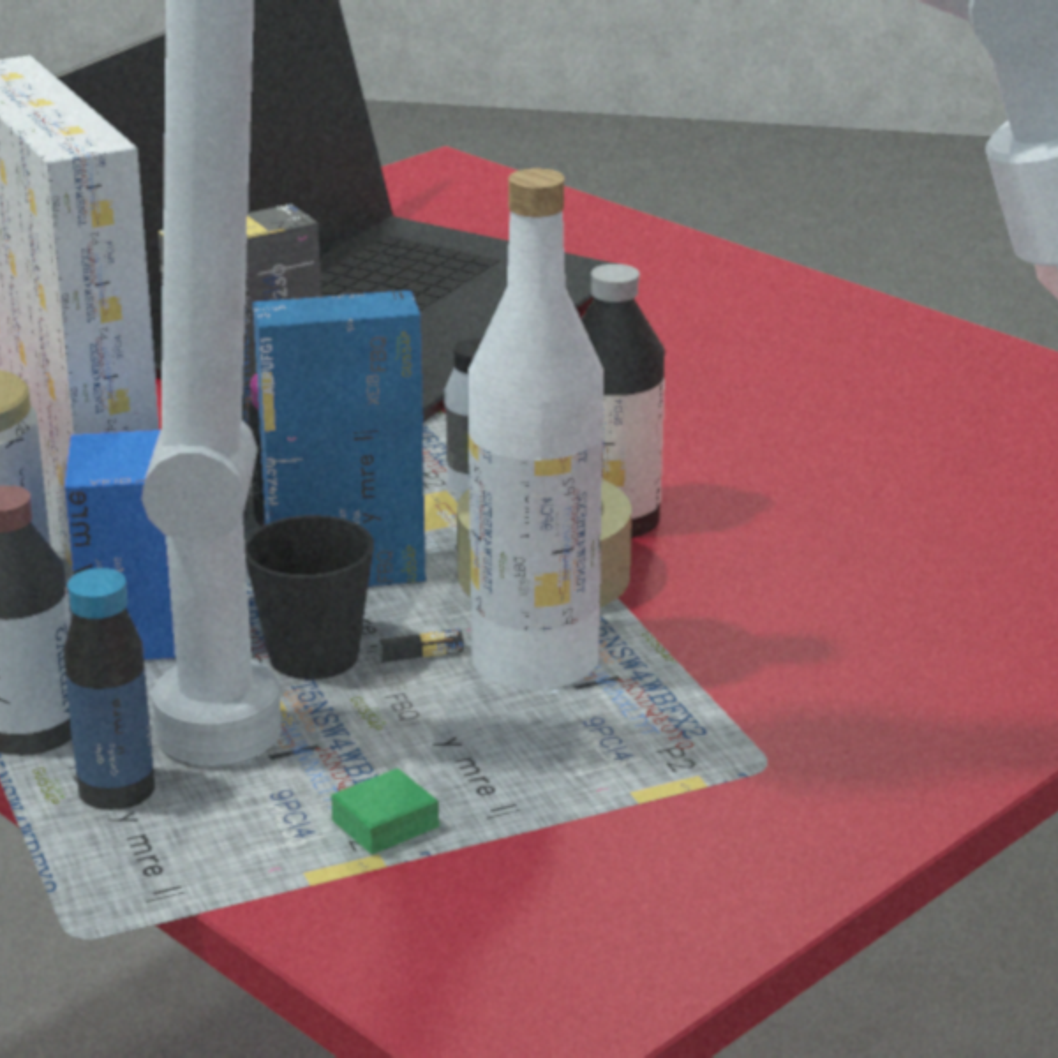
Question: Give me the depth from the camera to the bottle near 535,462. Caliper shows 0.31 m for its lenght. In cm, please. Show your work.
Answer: True size: about 31.0 cm (from the question)
Opposite edges: (536, 170), (536, 688)
Apparent size = 688 - 170 = 518 px
Focal length: about 2380 px
Depth = focal length * true size / apparent size = 2380 * 31.0 / 518 = 142.4 cm
